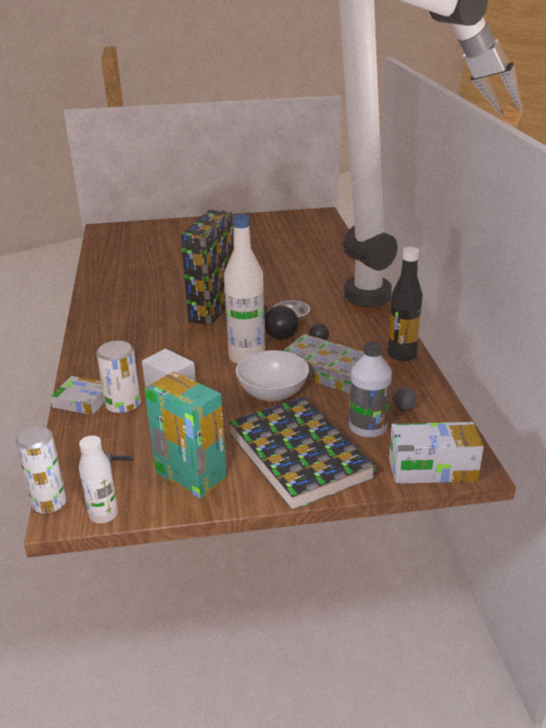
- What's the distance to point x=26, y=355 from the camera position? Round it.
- 112 inches
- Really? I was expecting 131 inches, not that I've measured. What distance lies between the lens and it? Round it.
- 112 inches
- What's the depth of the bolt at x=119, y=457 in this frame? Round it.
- 49 inches
